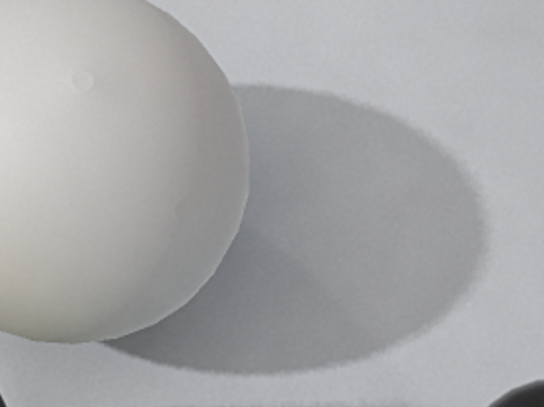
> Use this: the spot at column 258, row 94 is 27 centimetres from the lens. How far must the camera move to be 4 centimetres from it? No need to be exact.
Going by the figure you gave, it's 23 centimetres.
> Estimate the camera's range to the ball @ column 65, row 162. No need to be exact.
That's 18 centimetres.
